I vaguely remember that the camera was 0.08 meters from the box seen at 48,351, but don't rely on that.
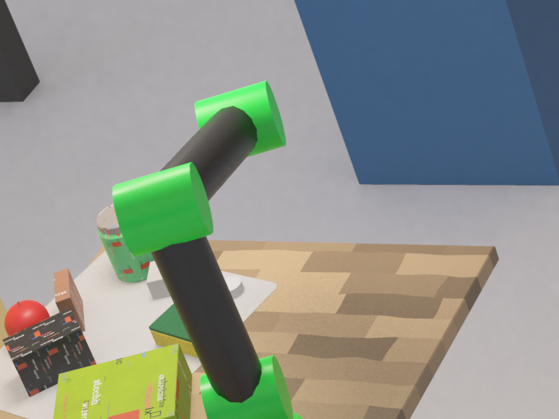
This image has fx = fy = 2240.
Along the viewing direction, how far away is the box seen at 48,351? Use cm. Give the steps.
Real span ≈ 11.7 cm
Edges: (16, 368), (83, 336)
Span in pixels = √((83 − 16)² + (368 − 336)²) = 74 px
Depth = focal length × real span / span in pixels = 2240 × 11.7 / 74 = 354.2 cm
